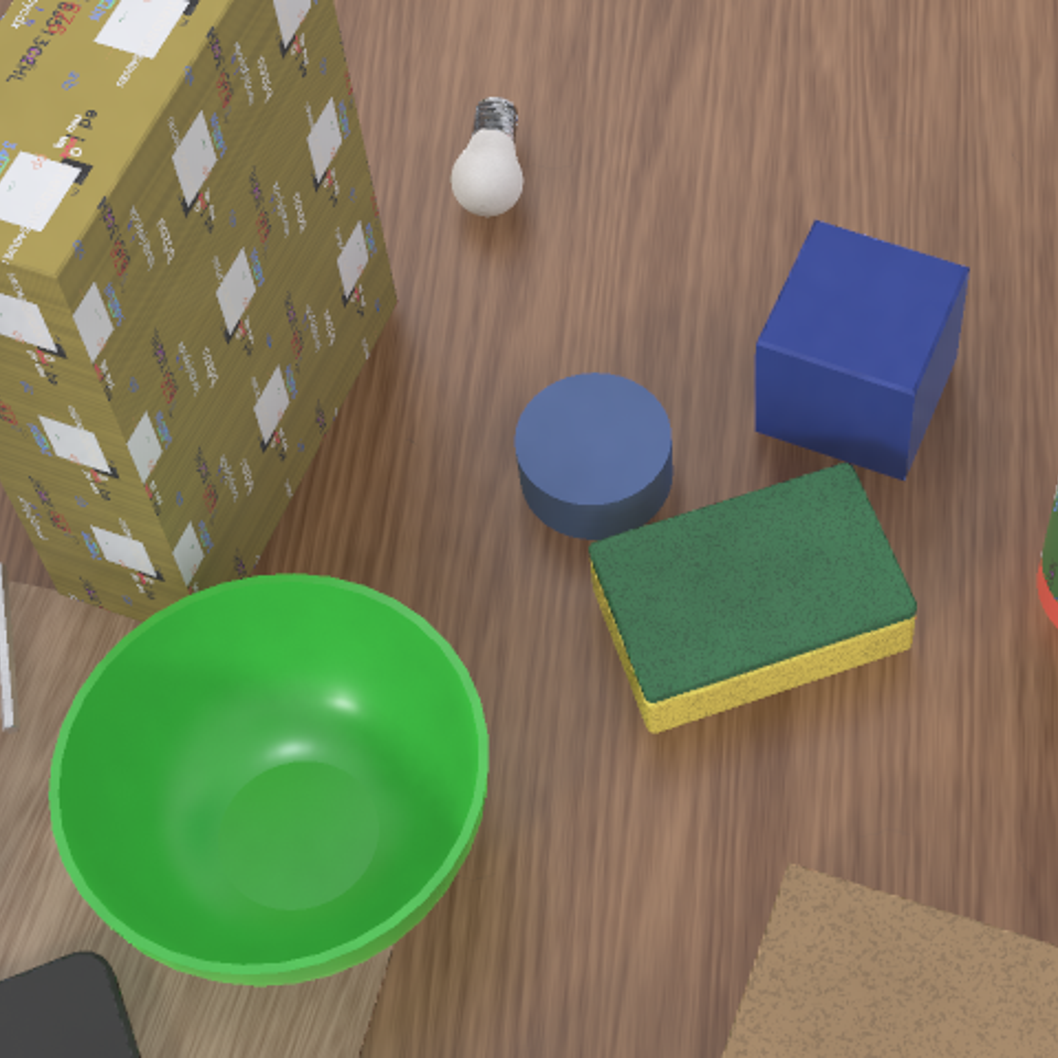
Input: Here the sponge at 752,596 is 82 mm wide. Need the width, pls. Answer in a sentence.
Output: The answer is 82 mm.
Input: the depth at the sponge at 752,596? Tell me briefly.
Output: 940 mm.
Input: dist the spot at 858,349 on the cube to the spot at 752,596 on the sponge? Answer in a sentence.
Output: I get 112 mm.
